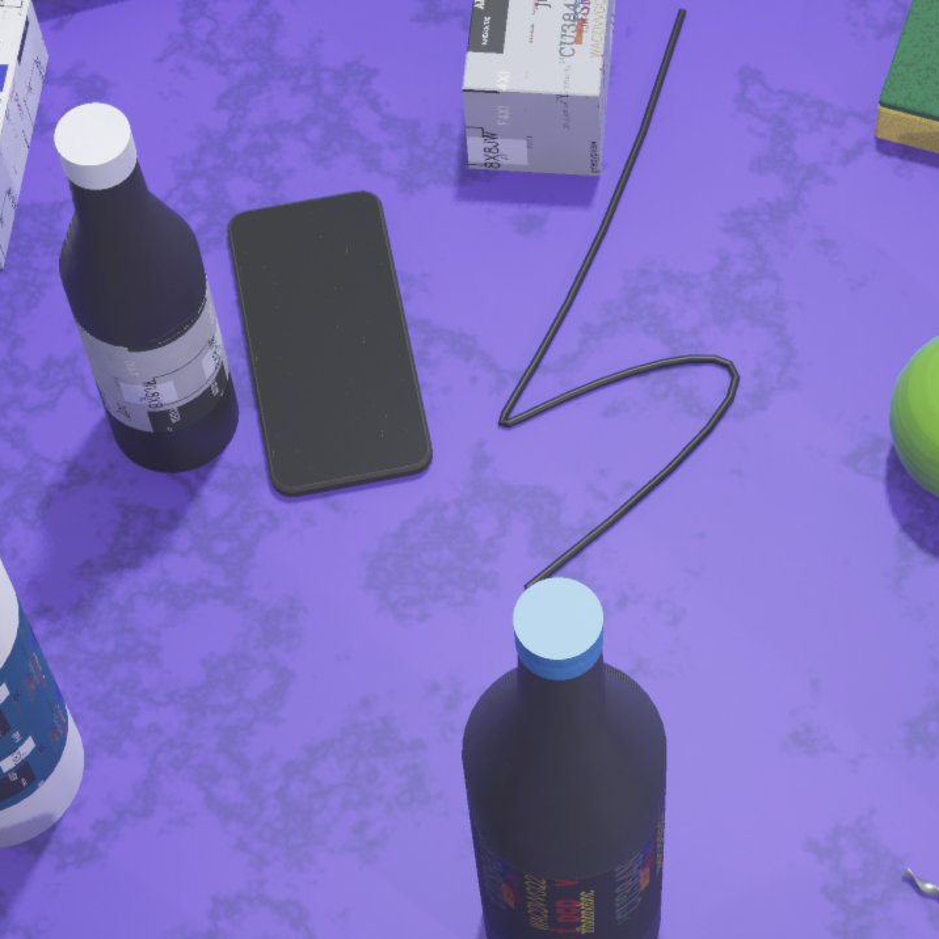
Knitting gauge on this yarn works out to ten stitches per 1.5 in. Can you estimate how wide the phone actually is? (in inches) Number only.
3
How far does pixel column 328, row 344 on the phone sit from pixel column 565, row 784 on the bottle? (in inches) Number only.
15.2
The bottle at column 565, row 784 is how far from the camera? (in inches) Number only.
38.7
